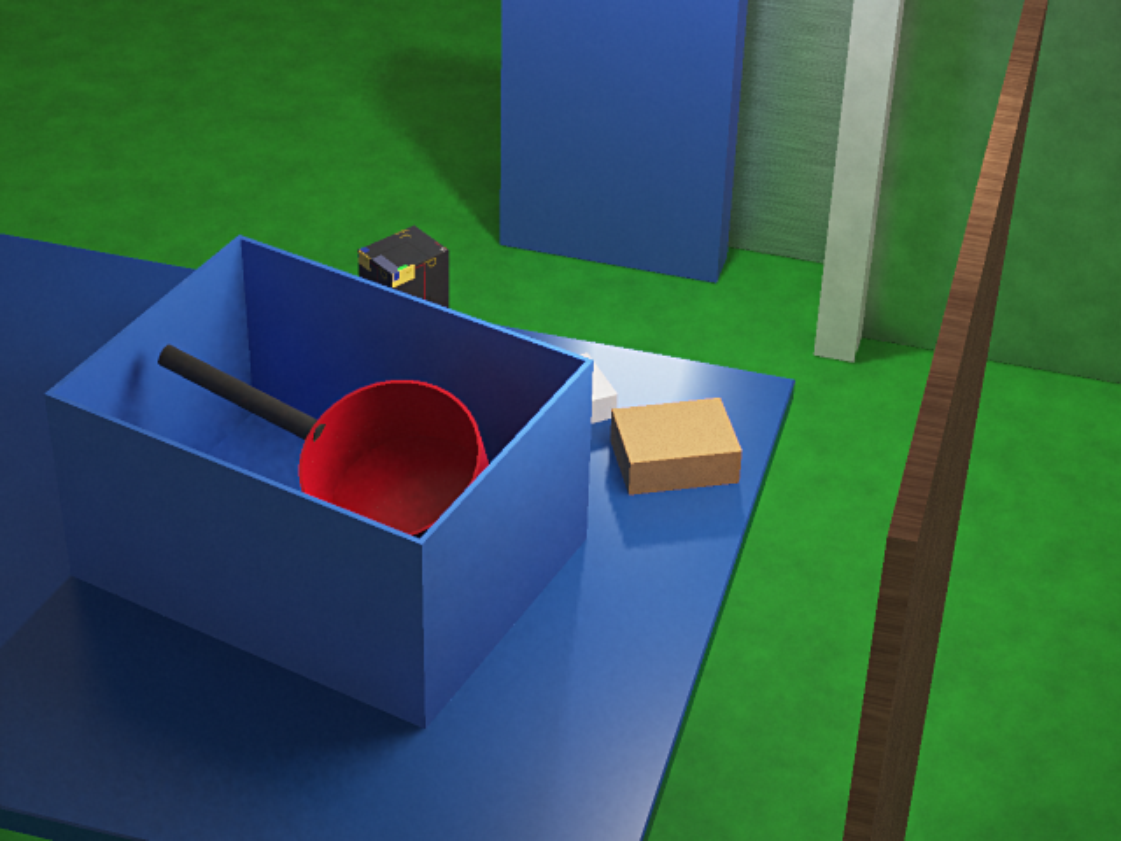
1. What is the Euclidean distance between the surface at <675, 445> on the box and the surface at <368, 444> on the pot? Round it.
approximately 1 foot
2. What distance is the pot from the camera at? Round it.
approximately 7 feet
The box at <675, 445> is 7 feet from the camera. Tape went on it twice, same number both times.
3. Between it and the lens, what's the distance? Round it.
7 feet
